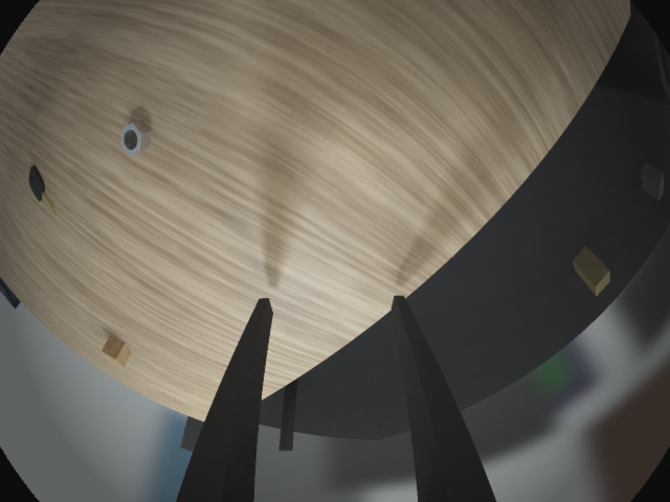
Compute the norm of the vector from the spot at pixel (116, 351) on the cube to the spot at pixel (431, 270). 0.294 metres
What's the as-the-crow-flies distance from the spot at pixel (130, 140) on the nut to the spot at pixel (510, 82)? 0.157 metres
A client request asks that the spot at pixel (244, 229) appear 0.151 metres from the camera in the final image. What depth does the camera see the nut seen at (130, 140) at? 0.069 metres
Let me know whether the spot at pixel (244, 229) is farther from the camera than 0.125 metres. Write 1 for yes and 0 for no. 0
